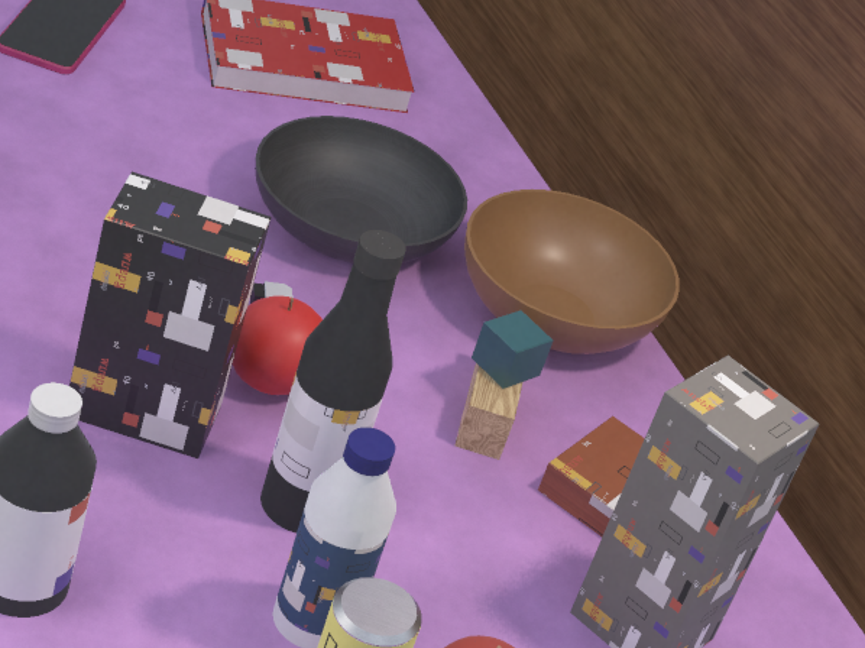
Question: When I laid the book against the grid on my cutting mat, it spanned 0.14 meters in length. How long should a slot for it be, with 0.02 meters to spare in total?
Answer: 0.16 meters

